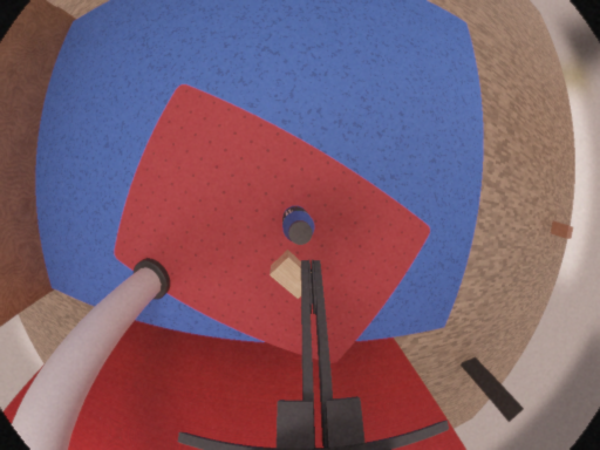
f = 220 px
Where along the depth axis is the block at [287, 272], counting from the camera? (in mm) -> 359mm.
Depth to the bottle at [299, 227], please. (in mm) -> 274mm.
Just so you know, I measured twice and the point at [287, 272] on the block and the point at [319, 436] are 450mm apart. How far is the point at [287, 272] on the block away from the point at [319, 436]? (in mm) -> 450mm.
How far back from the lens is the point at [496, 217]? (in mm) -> 1280mm.
